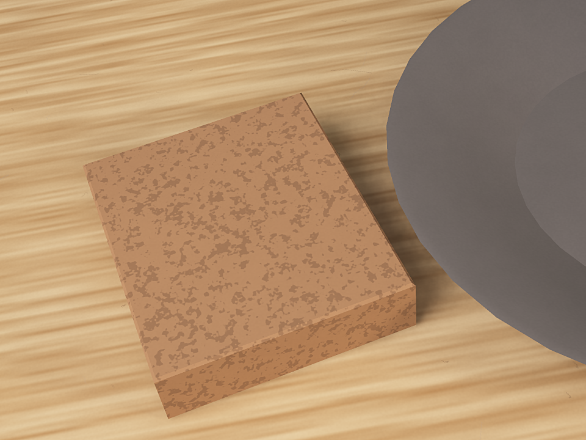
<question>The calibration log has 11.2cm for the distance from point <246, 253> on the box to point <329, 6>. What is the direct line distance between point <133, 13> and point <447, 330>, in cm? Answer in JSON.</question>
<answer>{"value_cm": 15.3}</answer>
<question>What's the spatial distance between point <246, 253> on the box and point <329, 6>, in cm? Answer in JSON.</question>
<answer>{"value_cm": 11.2}</answer>
